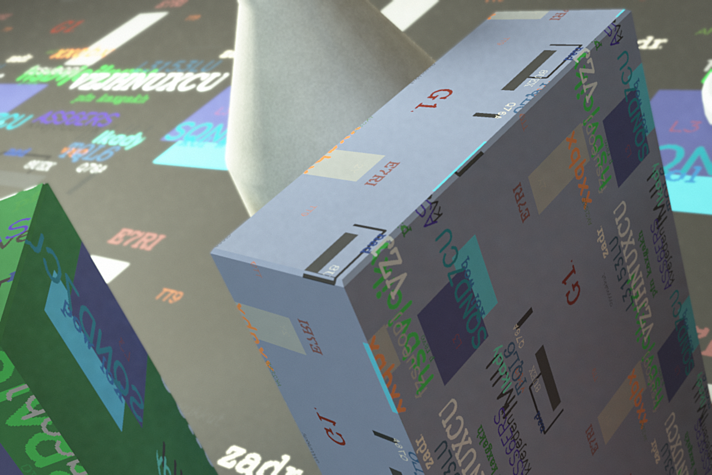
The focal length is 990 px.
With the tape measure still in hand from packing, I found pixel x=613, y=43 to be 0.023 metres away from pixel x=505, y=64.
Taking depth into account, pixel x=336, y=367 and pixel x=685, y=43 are 0.443 metres apart.
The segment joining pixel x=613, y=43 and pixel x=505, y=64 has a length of 0.023 metres.
